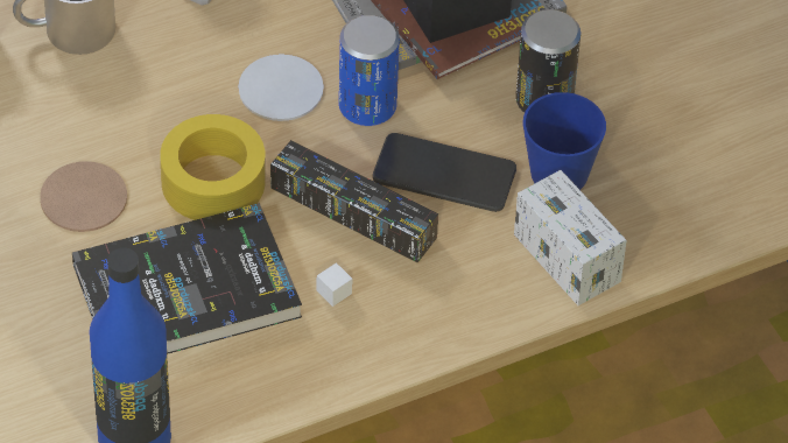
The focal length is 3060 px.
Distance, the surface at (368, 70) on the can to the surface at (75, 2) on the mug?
Around 35 cm
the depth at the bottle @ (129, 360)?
Around 301 cm
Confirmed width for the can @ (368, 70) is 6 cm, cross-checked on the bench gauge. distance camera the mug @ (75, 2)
Around 321 cm
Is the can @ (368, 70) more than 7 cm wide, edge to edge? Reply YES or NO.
NO
